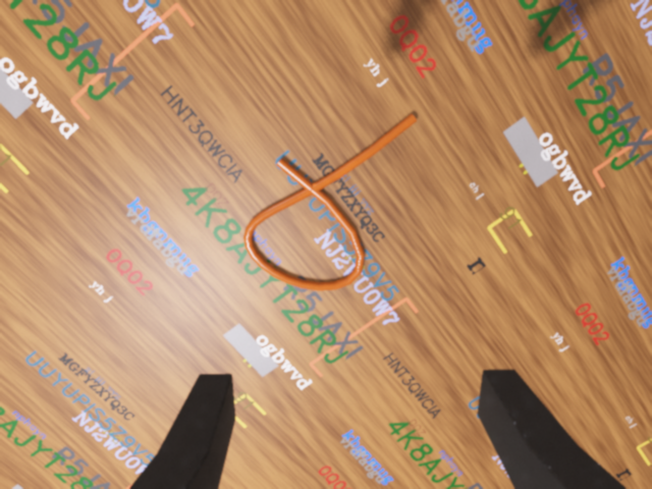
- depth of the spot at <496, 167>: 30 centimetres
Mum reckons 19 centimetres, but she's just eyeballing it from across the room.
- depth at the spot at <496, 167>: 30 centimetres
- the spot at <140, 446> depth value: 36 centimetres
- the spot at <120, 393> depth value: 35 centimetres
